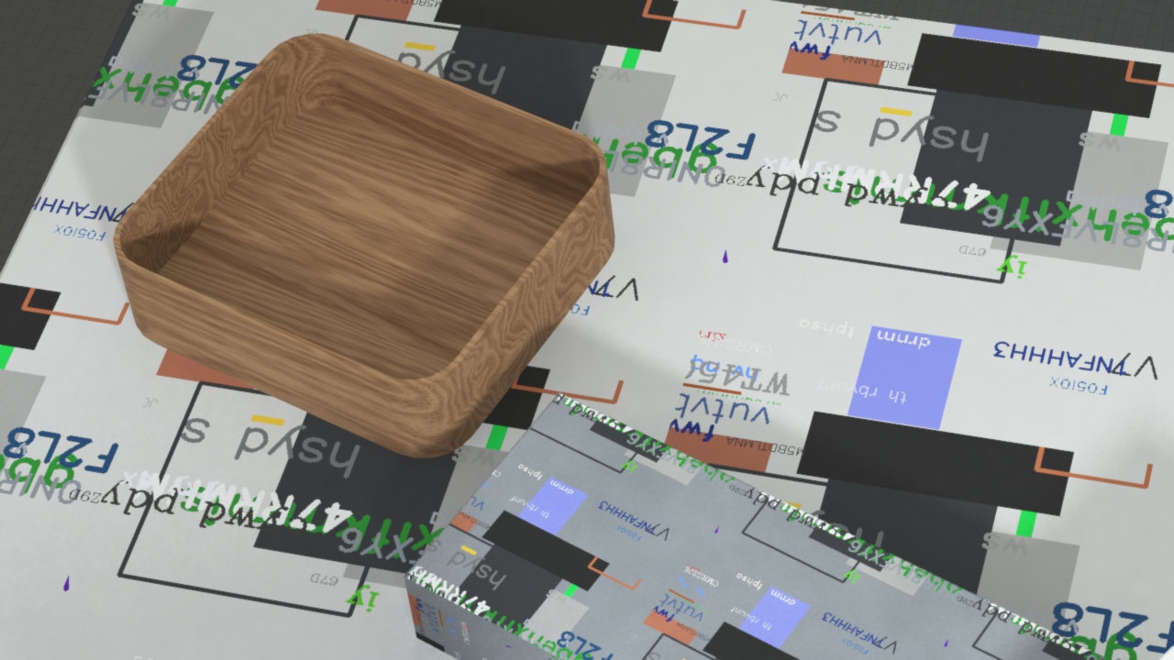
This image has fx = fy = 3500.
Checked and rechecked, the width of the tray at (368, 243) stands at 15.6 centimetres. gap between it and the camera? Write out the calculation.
True span = 15.6 cm (given)
Endpoints: (178, 153), (558, 324)
Apparent span = sqrt((558 - 178)^2 + (324 - 153)^2) = 417 px
Distance from the camera = focal length * true span / apparent span = 3500 * 15.6 / 417 = 130.9 cm
